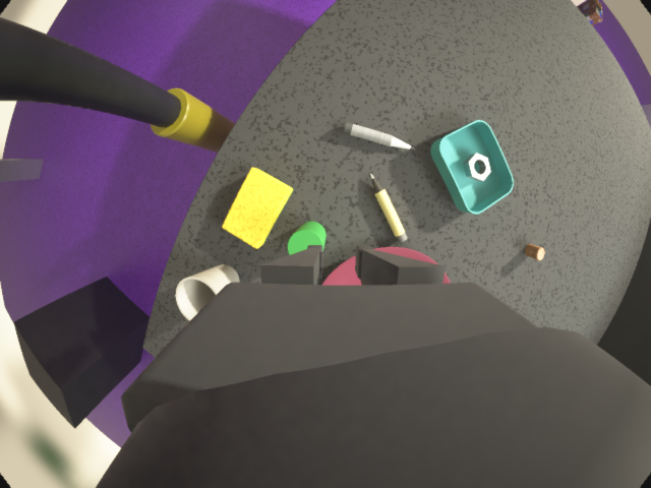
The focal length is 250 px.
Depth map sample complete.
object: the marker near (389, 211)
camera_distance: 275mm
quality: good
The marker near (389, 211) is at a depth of 275mm.
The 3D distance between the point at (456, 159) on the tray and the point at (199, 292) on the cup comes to 362mm.
